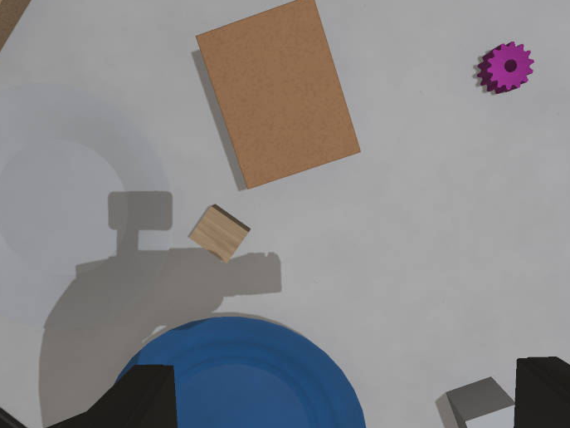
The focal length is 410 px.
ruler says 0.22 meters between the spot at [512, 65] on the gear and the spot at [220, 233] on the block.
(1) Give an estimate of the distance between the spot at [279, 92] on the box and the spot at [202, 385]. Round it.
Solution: 0.21 meters
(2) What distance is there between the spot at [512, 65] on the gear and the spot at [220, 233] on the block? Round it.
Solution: 0.22 meters
